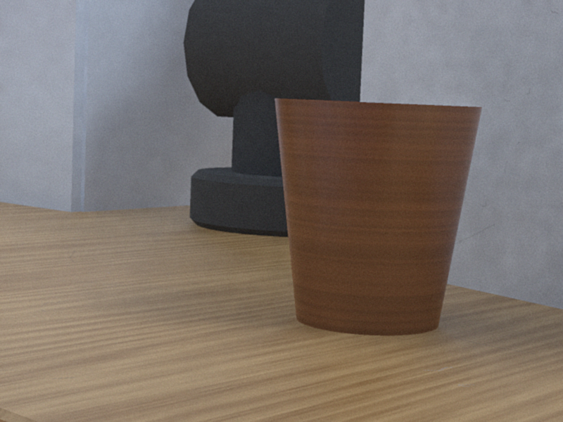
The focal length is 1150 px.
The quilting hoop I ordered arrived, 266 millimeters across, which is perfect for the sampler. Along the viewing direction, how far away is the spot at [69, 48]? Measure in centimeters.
~78.5 centimeters
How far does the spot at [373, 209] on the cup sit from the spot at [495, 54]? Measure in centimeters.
~14.4 centimeters
